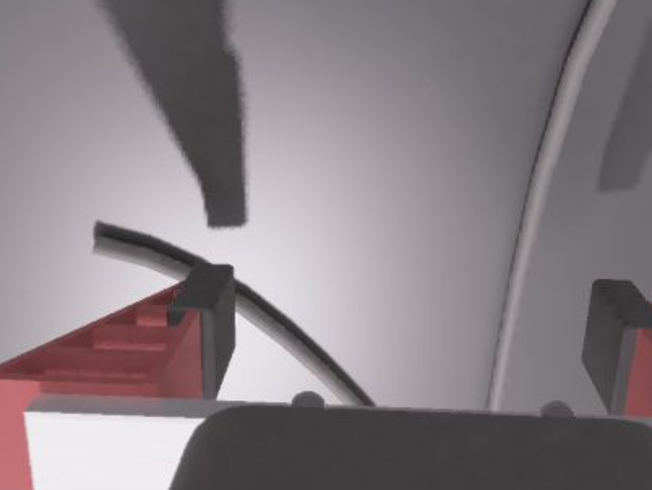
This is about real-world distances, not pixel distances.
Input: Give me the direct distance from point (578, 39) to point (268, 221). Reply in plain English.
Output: From point (578, 39) to point (268, 221) it is 7.3 centimetres.
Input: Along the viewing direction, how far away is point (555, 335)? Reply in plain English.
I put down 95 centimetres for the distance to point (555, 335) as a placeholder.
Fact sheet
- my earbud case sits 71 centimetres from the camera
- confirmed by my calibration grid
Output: The z-distance from the camera to point (555, 335) is 19.6 centimetres.
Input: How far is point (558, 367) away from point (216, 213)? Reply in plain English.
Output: Measured point to point, point (558, 367) and point (216, 213) are 10 centimetres apart.
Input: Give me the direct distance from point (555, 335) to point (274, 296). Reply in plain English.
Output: In the real scene, point (555, 335) and point (274, 296) are separated by 7.2 centimetres, point to point.
